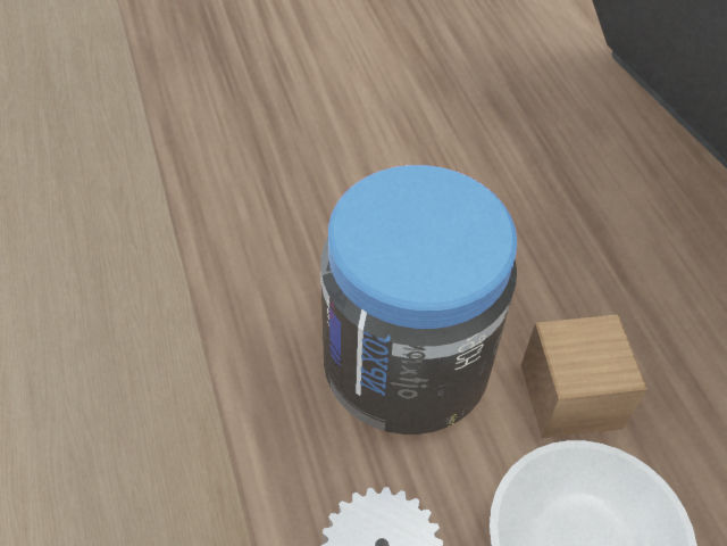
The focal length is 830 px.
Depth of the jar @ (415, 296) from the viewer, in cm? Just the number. 28.3
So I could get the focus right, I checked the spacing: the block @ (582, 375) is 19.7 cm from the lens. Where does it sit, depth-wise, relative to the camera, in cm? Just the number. 19.7
